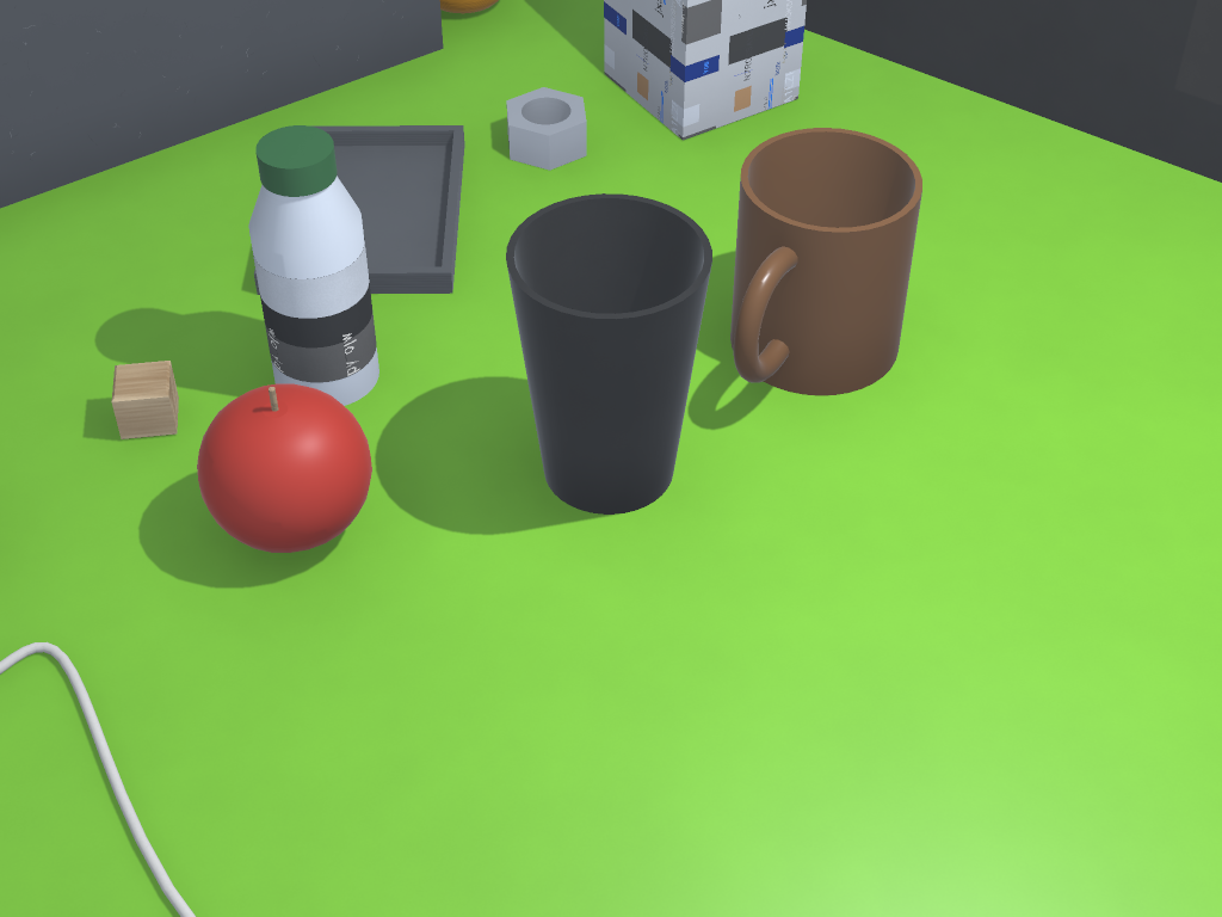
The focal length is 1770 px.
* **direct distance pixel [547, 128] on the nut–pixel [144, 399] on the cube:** 25.7 cm
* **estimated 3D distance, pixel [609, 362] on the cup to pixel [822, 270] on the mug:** 12 cm
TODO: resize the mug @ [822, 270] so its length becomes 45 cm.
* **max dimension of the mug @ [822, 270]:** 11.3 cm
